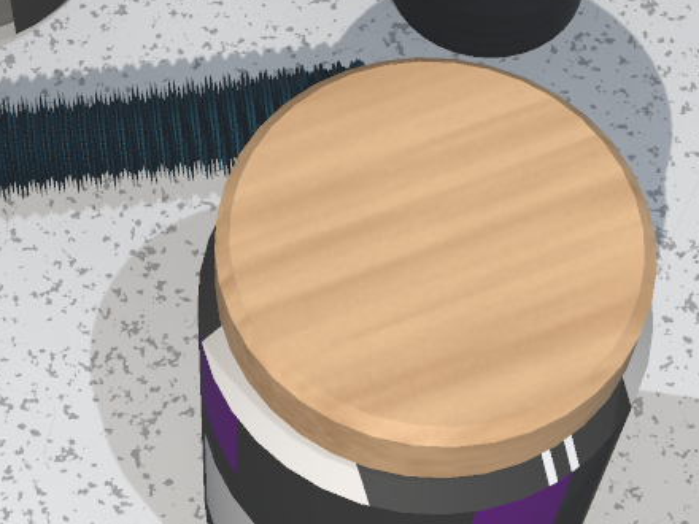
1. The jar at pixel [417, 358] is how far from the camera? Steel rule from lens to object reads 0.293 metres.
0.293 metres.
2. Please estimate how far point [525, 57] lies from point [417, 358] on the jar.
0.166 metres.
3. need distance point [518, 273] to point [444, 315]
0.013 metres.
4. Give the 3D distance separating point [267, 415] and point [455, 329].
0.032 metres.
